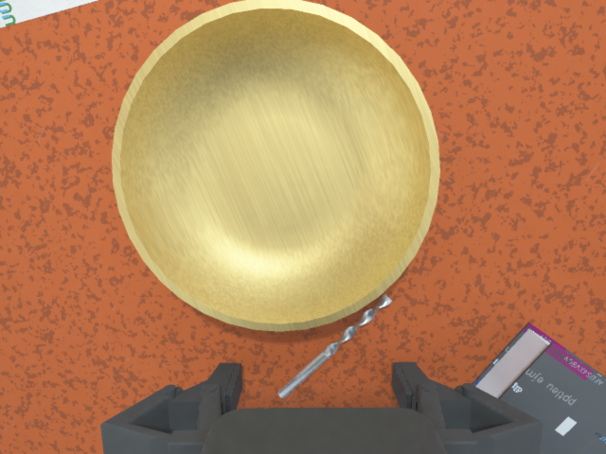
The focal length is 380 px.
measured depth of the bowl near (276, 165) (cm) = 15
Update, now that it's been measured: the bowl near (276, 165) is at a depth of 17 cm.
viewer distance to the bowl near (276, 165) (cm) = 17
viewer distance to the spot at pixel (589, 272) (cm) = 17
